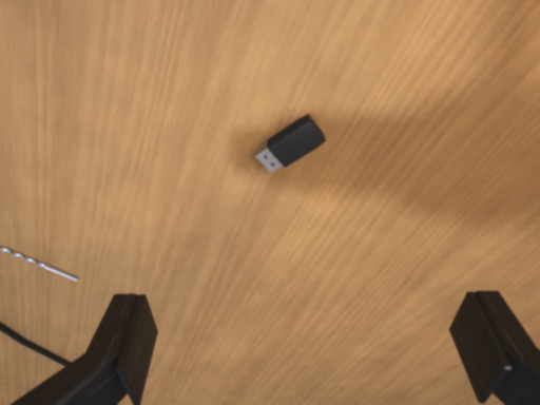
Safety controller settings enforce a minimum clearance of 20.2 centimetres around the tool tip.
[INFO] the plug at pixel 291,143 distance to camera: 20.1 centimetres.
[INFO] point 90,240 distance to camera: 25.8 centimetres.
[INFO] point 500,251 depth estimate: 27.3 centimetres.
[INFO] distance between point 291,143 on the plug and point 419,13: 8.1 centimetres.
